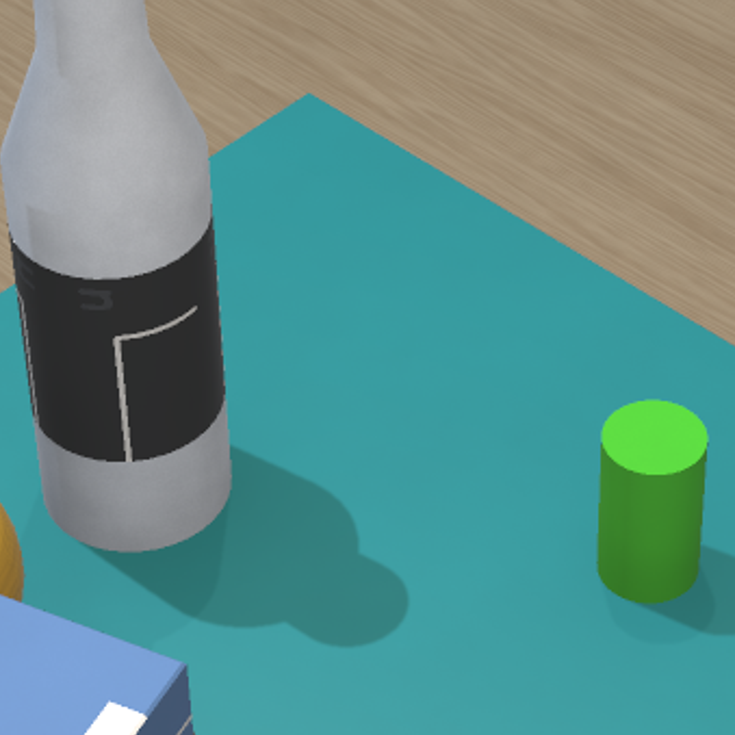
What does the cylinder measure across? About 3.1 cm across.
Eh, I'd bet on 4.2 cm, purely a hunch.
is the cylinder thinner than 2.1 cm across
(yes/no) no
